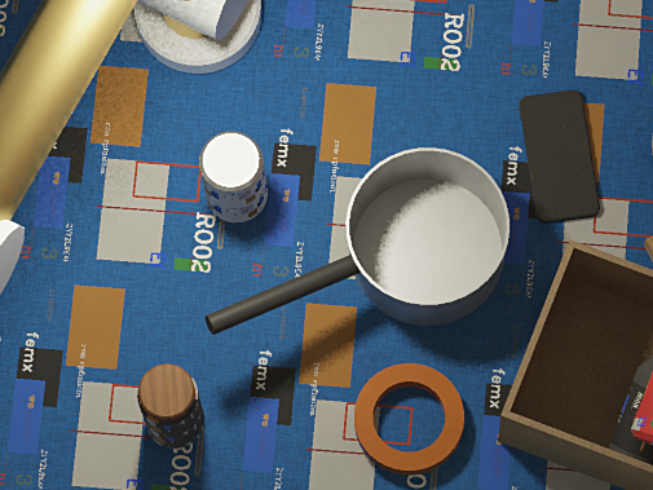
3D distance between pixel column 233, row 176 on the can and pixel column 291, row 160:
15 cm
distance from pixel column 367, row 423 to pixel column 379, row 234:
21 cm
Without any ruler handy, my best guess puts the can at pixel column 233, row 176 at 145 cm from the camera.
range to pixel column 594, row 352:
347 cm
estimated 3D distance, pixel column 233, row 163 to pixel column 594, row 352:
43 cm
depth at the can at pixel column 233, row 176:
341 cm
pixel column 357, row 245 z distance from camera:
351 cm
